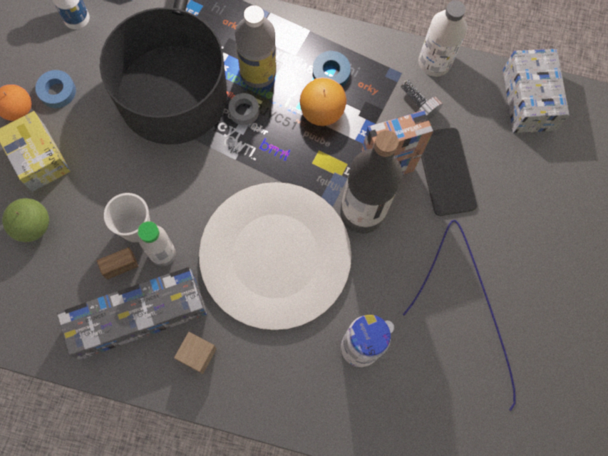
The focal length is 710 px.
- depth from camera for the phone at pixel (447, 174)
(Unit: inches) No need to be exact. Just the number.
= 48
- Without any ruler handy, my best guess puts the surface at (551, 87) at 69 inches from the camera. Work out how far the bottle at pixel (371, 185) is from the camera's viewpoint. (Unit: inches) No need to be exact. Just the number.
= 40
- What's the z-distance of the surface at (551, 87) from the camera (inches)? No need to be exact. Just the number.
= 48
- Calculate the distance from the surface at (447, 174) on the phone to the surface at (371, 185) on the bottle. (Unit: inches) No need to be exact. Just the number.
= 11
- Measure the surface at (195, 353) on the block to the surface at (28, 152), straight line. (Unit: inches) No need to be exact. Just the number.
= 17
